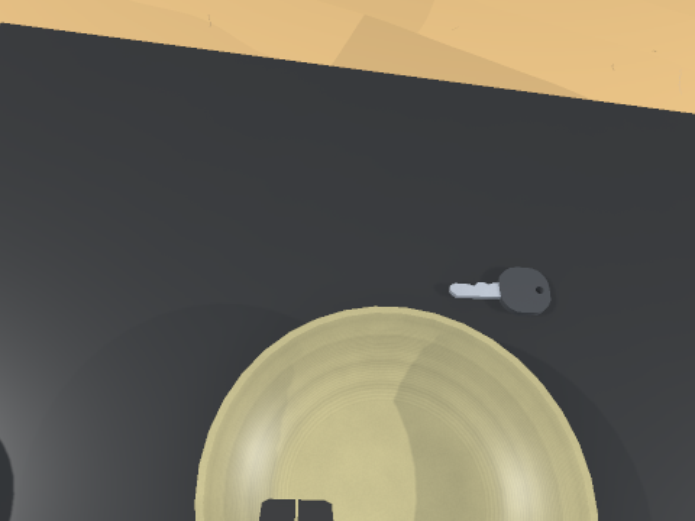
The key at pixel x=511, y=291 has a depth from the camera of 29.1 centimetres.
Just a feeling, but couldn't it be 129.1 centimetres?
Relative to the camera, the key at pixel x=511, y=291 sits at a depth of 29.1 centimetres.
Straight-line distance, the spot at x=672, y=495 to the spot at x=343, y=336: 15.5 centimetres.
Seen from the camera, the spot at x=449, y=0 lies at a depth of 39.6 centimetres.
